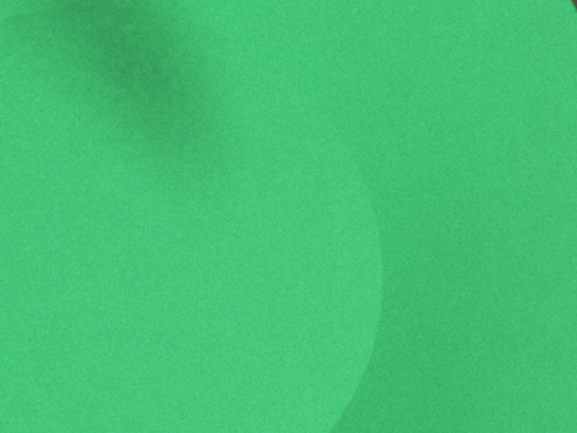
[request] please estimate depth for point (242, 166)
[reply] around 18.7 cm
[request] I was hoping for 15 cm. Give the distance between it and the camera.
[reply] around 18.7 cm
